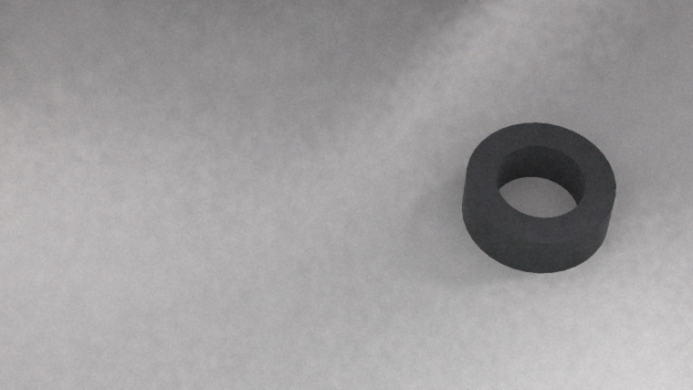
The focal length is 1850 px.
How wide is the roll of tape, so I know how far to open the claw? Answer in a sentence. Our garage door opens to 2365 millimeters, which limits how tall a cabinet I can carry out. That'd be about 53 millimeters.
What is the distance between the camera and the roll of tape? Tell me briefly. 652 millimeters.
